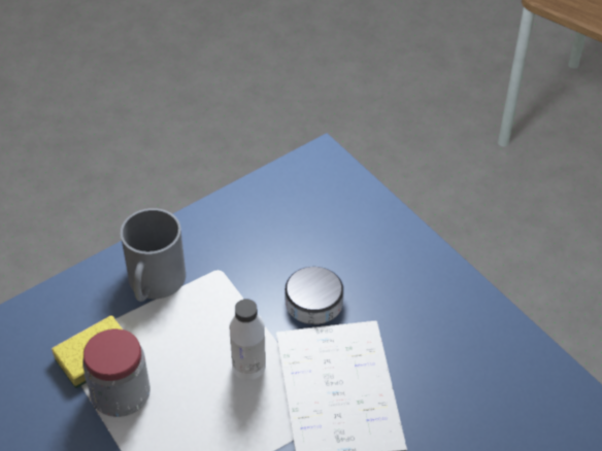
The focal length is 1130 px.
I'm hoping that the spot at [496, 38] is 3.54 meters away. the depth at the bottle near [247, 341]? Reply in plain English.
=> Roughly 1.48 meters from the viewpoint.
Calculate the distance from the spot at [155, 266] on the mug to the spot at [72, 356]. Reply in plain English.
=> Straight line: 0.17 meters.
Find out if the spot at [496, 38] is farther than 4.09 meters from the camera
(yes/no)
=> No.
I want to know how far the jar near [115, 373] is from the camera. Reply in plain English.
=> The jar near [115, 373] sits about 1.43 meters away.
